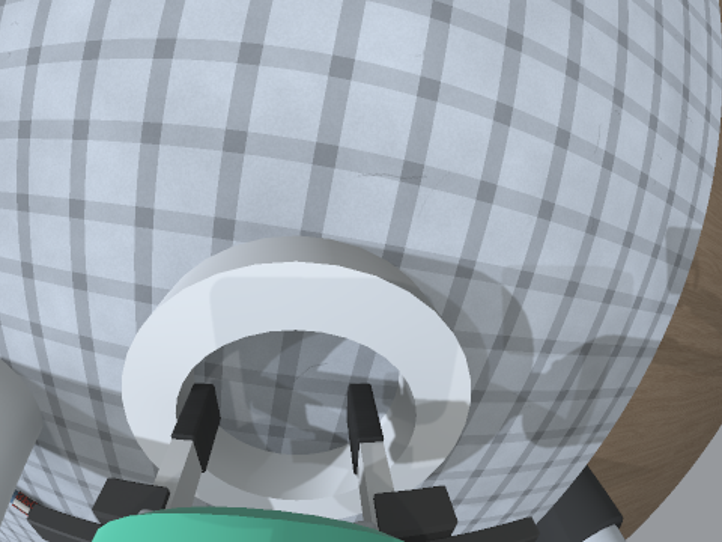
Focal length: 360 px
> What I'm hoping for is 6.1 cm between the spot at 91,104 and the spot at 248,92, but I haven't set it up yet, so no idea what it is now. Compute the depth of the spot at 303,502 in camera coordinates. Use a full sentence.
Measured from the camera, the spot at 303,502 is 11.6 cm away.
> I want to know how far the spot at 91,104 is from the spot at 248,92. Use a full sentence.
Measured in 3D, the distance from the spot at 91,104 to the spot at 248,92 is 5.2 cm.
